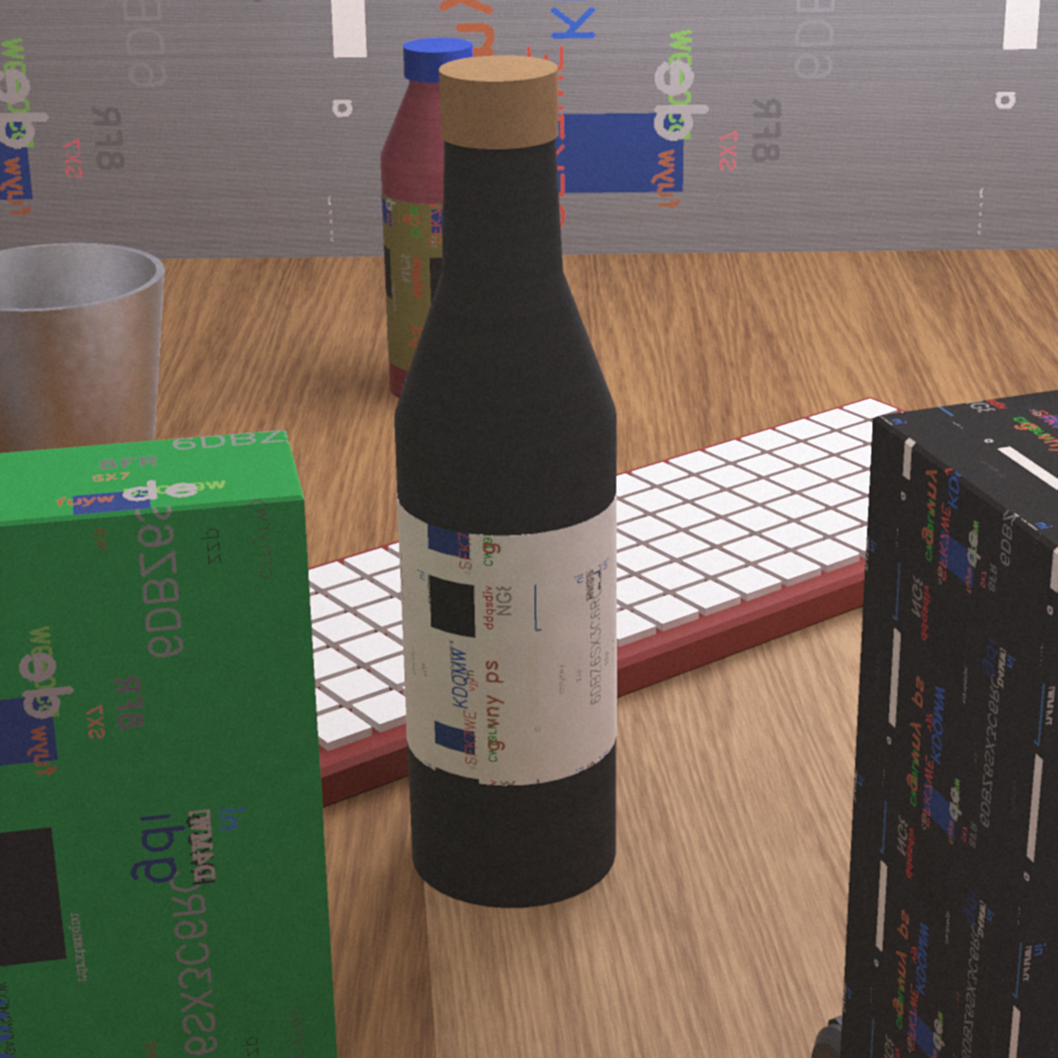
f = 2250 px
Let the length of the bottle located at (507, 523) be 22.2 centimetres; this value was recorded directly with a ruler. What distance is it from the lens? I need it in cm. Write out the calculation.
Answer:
Actual size = 22.2 cm (as stated)
Opposite edges: (505, 56), (505, 908)
Size in the image = 908 - 56 = 852 px
Depth = focal length * actual size / size in the image = 2250 * 22.2 / 852 = 58.6 cm
